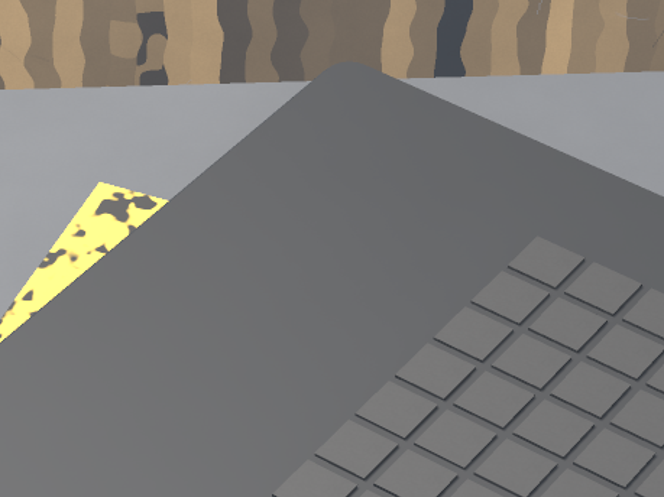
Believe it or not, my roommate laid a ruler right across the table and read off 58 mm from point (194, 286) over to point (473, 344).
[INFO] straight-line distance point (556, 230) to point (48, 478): 125 mm
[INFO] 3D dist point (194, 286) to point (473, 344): 58 mm
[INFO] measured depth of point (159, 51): 749 mm
